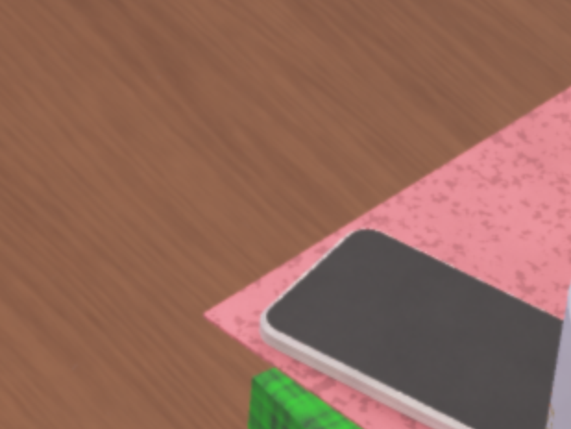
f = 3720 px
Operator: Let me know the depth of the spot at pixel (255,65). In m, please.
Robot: 2.6
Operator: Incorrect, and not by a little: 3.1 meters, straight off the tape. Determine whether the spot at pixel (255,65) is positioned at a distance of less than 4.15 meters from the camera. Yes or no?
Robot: Yes
